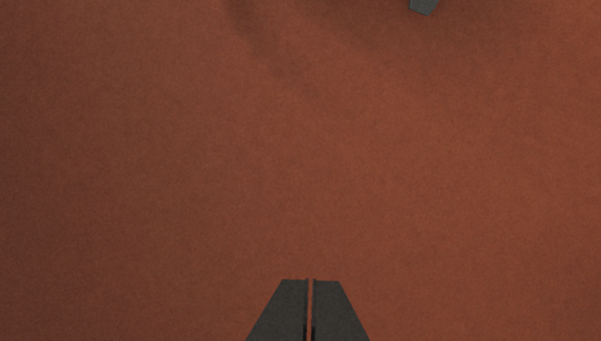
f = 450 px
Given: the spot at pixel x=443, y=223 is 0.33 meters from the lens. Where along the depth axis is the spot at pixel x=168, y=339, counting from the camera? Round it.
0.37 meters.
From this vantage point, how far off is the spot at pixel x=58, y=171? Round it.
0.34 meters.
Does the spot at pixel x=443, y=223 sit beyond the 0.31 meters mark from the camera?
Yes.
